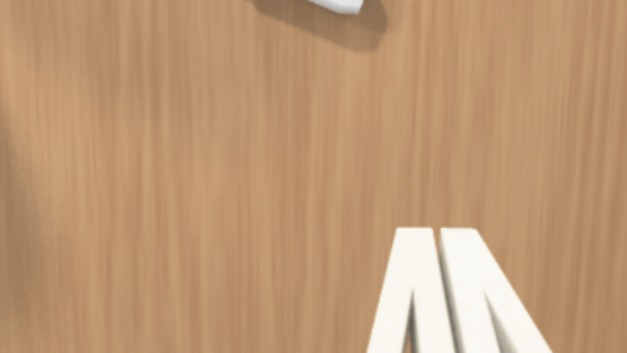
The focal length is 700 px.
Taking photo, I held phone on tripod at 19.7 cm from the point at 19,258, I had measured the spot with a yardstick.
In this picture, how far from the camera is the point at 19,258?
It's 19.7 cm.
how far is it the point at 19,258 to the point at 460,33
I get 13.5 cm.
